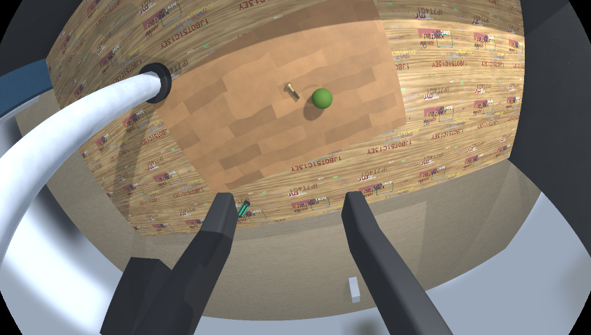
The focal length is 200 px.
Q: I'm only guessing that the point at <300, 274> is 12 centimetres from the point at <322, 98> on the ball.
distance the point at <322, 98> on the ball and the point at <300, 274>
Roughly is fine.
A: I'd say 230 centimetres.
